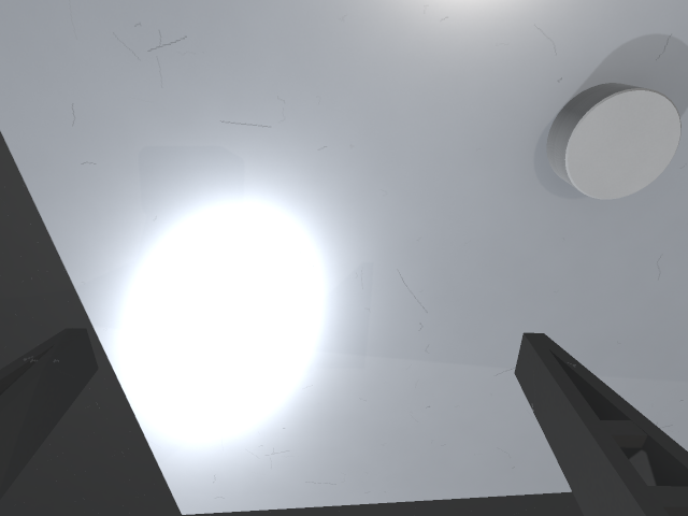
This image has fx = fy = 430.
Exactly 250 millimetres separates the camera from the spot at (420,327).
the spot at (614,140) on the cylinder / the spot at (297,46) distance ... 138 millimetres
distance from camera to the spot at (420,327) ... 250 millimetres
